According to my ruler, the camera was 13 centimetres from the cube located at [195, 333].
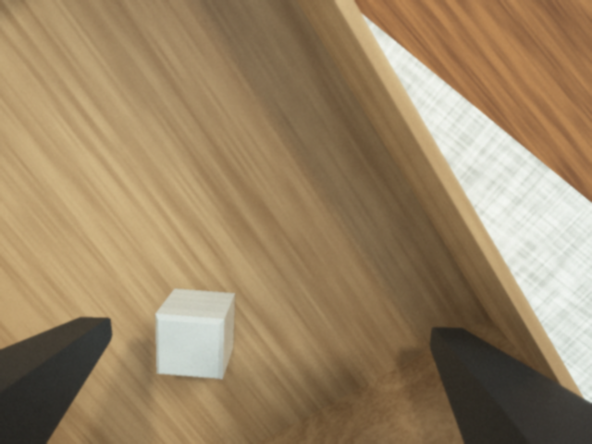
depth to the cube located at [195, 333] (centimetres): 13
